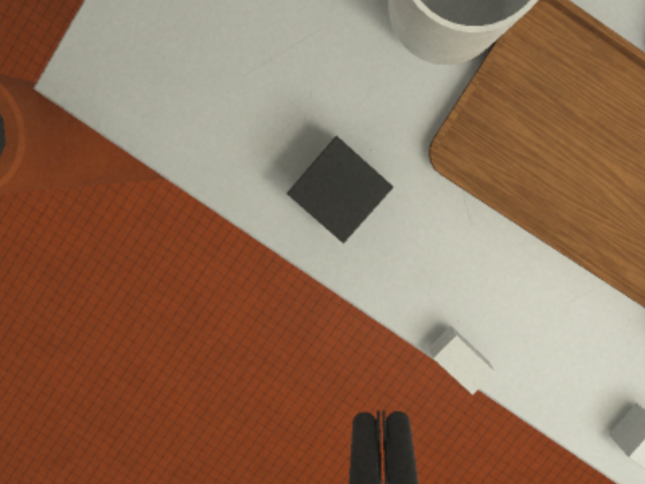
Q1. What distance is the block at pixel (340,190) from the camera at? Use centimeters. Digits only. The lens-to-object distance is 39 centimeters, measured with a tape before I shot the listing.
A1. 39

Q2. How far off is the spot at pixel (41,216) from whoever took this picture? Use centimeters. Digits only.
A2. 137.6

